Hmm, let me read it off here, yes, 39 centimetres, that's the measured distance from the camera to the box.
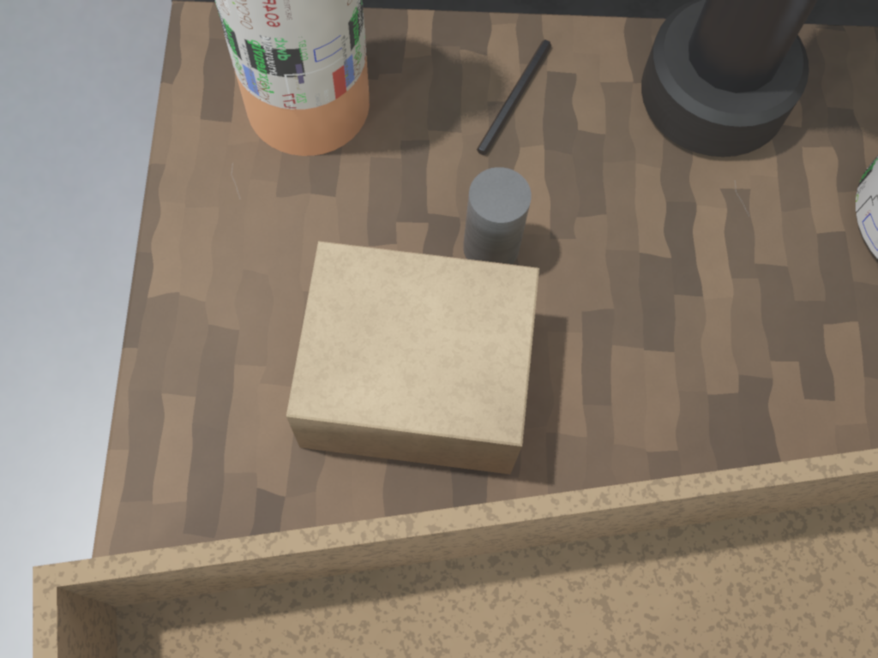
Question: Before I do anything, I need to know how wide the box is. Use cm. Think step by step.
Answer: Depth = 39.0 cm (your figure)
Edge pixels: (299, 343), (528, 371)
Apparent span = sqrt((528 - 299)^2 + (371 - 343)^2) = 231 px
Focal length ≈ 1000 px
True span = depth * apparent span / focal length = 39.0 * 231 / 1000 = 9.0 cm
